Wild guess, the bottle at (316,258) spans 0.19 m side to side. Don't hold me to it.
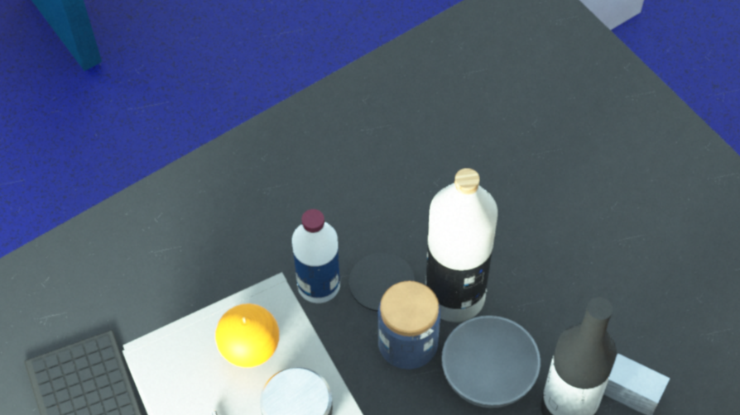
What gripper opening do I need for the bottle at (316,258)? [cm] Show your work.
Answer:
Distance ~ 176.5 cm
Endpoints: (294, 257), (338, 254)
Apparent span = sqrt((338 - 294)**2 + (257 - 254)**2) = 44 px
Focal length ~ 1280 px
Actual span = distance * apparent span / focal length = 176.5 * 44 / 1280 = 6.1 cm
